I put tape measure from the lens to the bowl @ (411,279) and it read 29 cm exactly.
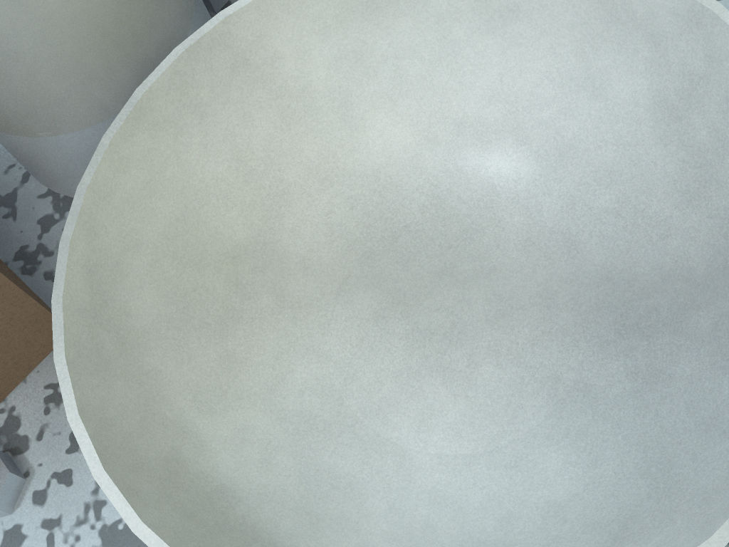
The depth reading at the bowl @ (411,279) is 29 cm.
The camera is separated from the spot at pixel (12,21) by 25.3 cm.
